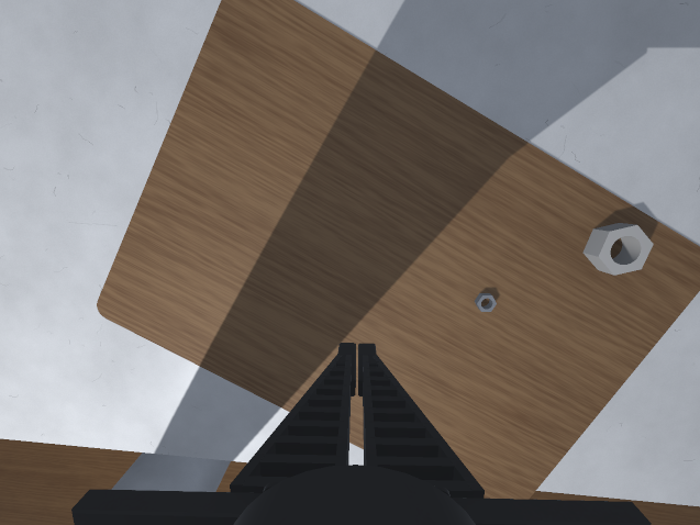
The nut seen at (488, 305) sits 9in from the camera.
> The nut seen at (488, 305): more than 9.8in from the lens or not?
No.
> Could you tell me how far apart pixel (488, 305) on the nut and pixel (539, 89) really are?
5.5in.
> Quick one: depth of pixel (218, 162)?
8.6in.
